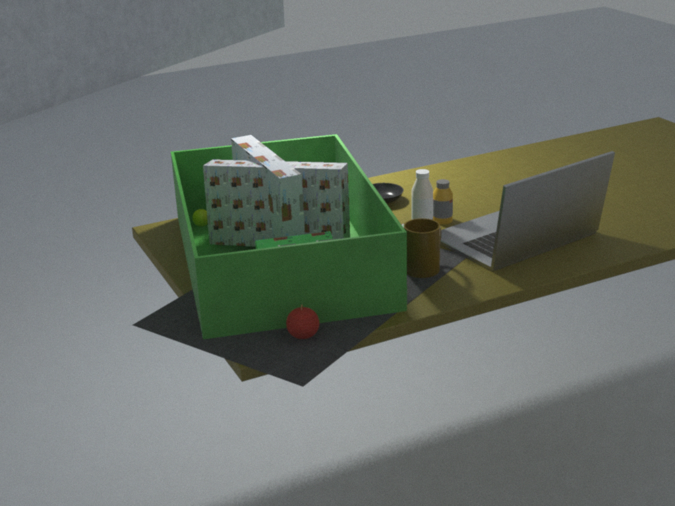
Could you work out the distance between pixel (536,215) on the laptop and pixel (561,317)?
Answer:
1.36m
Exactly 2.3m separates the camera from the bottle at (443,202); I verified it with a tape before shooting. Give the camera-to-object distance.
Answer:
2.3m
